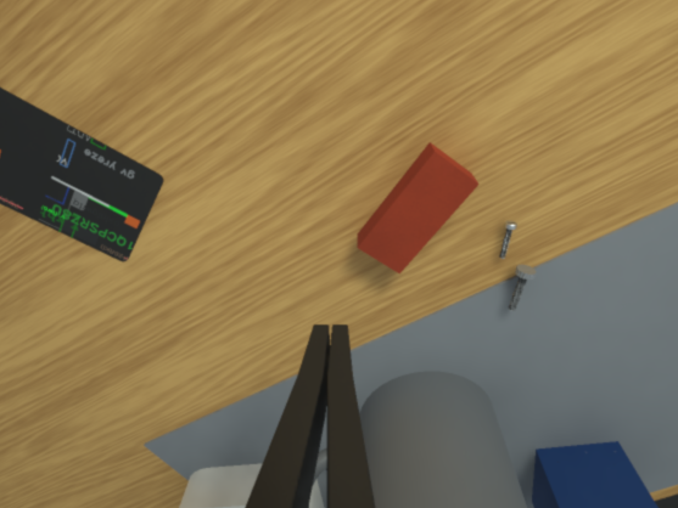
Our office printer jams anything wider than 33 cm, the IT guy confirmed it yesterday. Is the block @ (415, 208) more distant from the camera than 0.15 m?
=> yes
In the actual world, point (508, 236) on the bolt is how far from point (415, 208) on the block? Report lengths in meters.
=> 0.051 m
